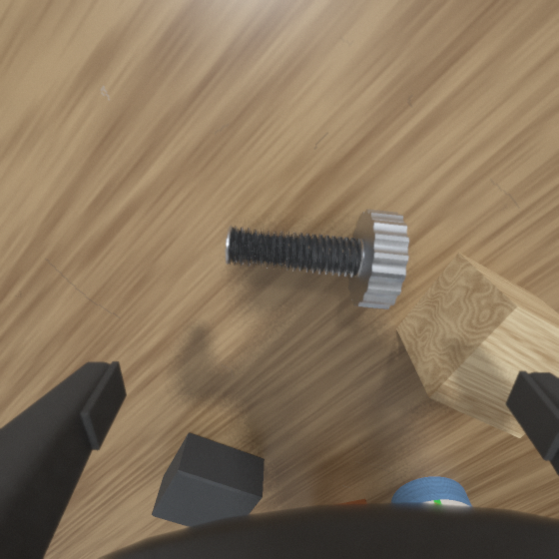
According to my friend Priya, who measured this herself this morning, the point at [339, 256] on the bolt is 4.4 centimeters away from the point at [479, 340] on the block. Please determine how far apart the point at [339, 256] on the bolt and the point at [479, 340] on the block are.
4.4 centimeters.
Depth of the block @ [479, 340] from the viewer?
Approx. 10.1 centimeters.
